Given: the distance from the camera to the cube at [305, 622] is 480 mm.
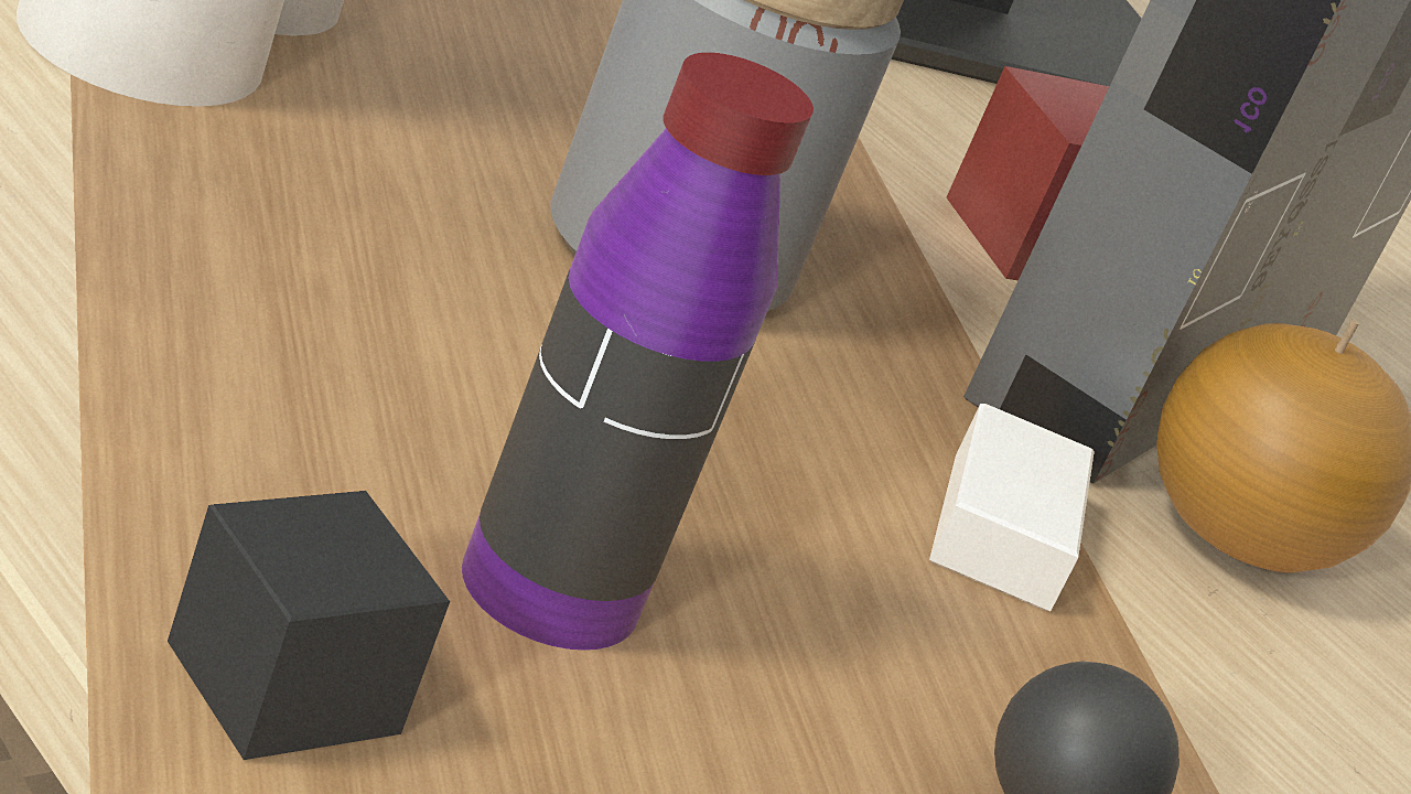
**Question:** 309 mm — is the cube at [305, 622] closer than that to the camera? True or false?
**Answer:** false

